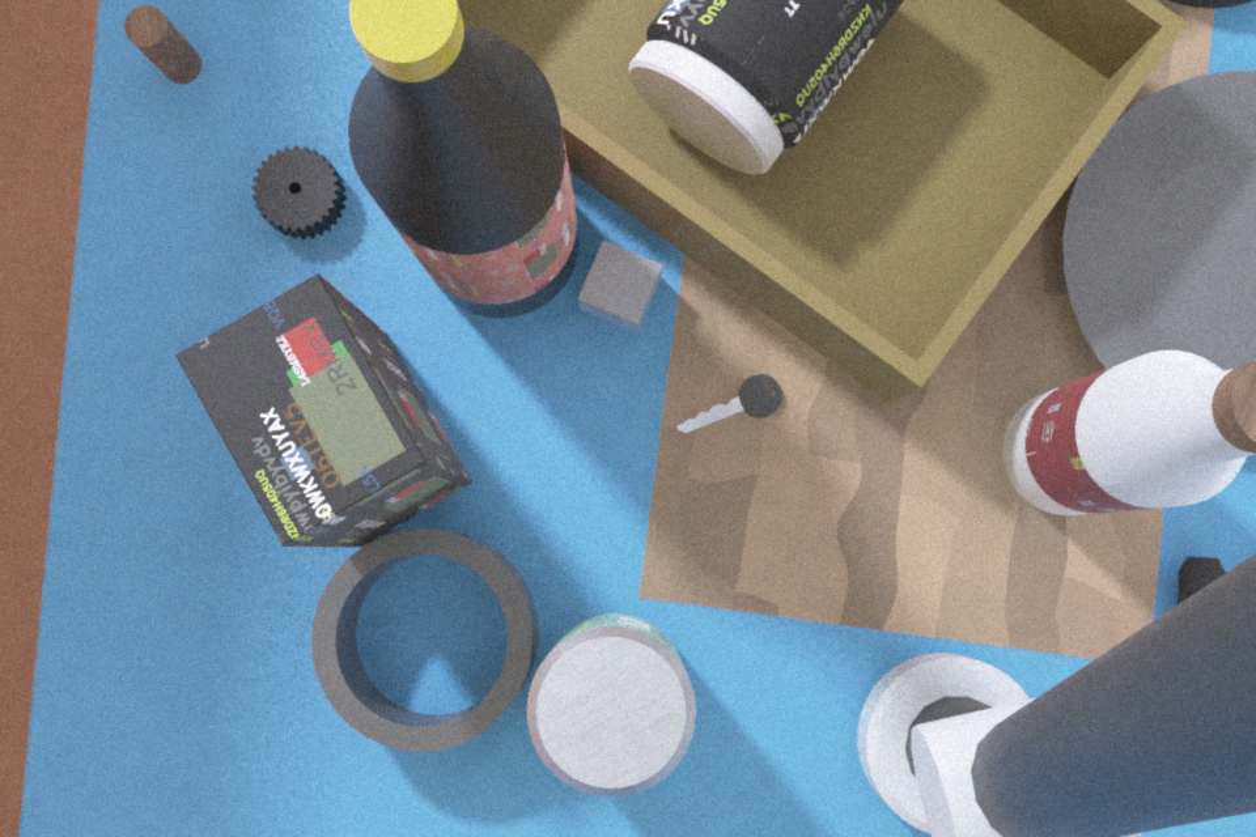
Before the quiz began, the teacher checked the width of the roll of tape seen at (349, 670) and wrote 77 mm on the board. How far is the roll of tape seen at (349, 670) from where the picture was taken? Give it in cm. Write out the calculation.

True size ≈ 7.7 cm (from the question)
Endpoints: (343, 718), (505, 556)
Apparent size = sqrt((505 - 343)^2 + (718 - 556)^2) = 229 px
Focal length ≈ 1450 px
Distance = focal length * true size / apparent size = 1450 * 7.7 / 229 = 48.8 cm
